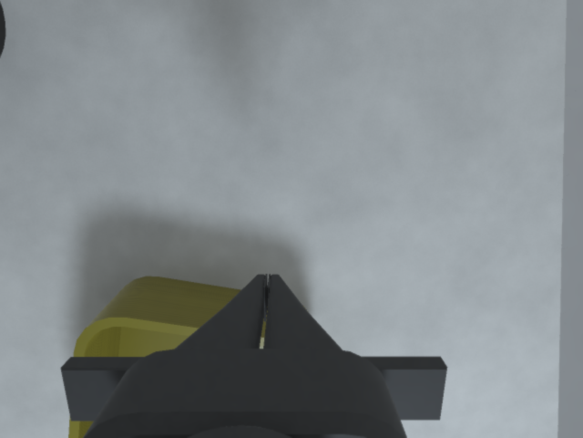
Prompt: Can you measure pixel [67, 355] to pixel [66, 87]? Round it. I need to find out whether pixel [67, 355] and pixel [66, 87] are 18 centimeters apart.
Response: 21 centimeters

